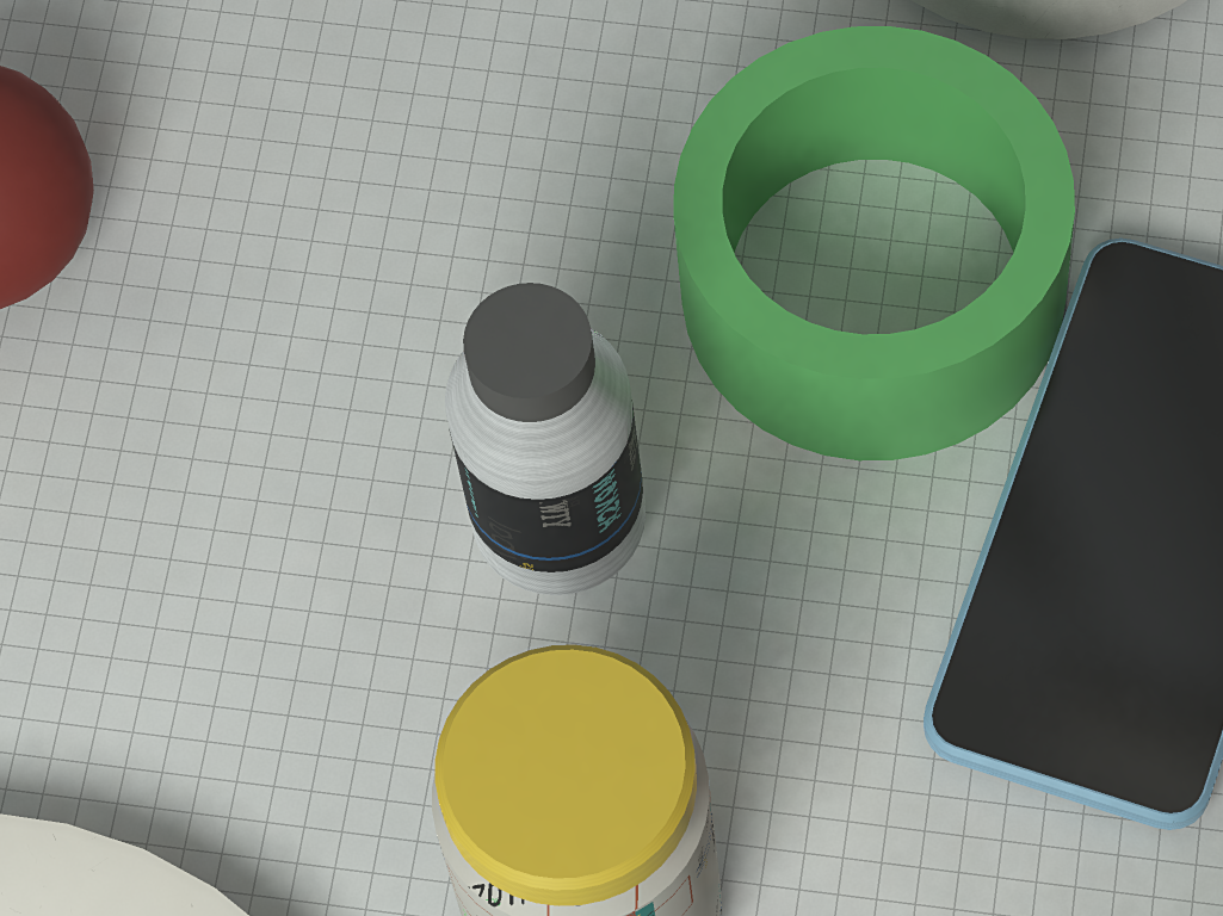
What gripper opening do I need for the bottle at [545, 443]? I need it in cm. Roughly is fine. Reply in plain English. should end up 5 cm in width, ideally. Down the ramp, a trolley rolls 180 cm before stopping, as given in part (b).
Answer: The bottle at [545, 443] has a width of 4 cm.
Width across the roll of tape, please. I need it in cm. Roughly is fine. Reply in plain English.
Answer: The true width of the roll of tape is 10 cm.
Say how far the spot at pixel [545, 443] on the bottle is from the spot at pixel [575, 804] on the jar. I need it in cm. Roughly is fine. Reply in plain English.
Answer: From the spot at pixel [545, 443] on the bottle to the spot at pixel [575, 804] on the jar it is 10 cm.
